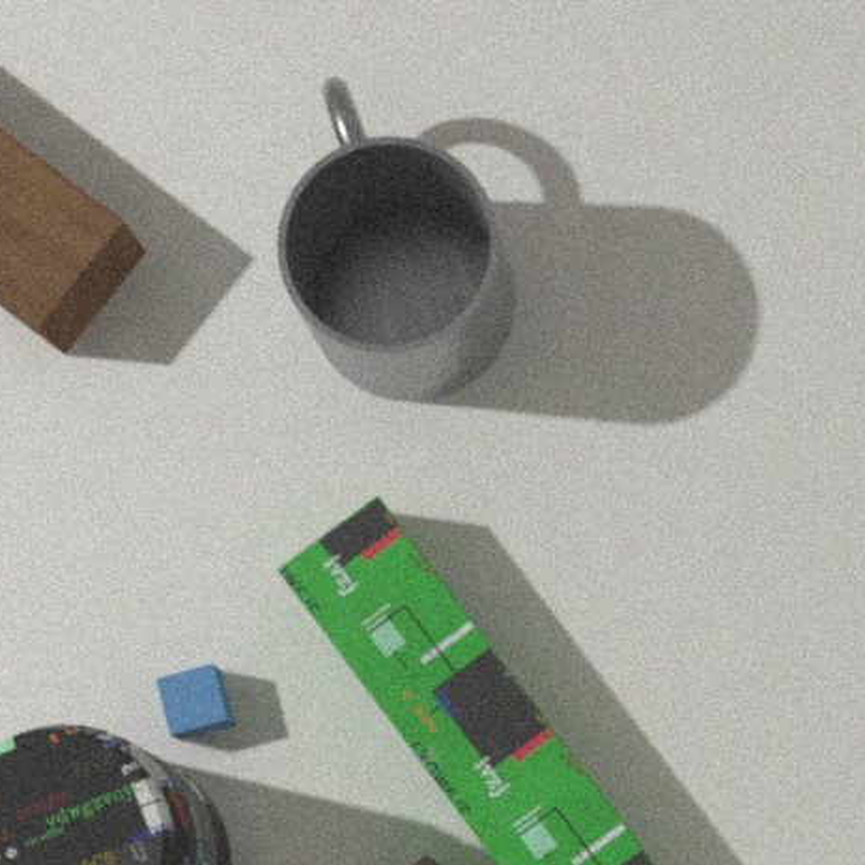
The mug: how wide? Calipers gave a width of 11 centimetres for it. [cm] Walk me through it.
True size ≈ 11.0 cm (from the question)
There's nothing to calculate: the width is 11.0 cm.
